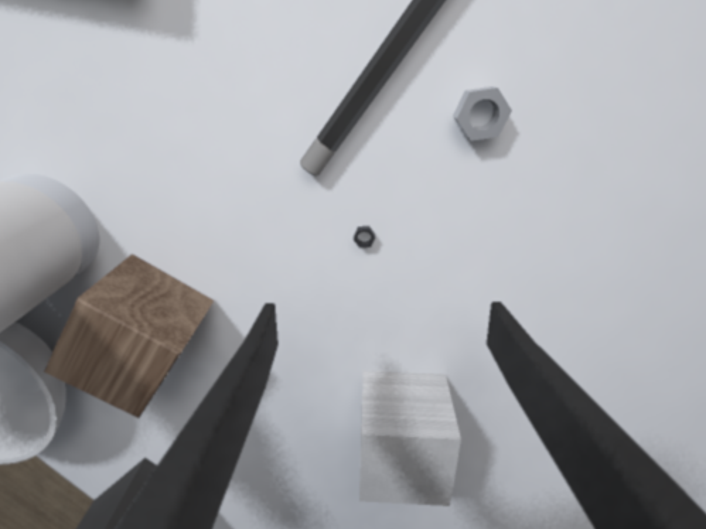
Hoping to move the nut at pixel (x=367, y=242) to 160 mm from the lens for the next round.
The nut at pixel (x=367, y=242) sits 212 mm from the camera.
